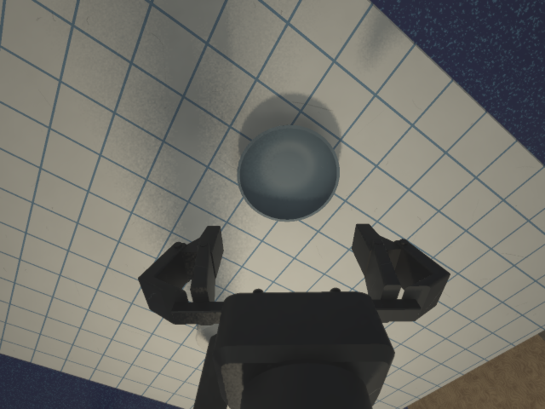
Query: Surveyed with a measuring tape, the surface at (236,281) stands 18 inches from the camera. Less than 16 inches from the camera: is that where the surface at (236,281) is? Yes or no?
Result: No
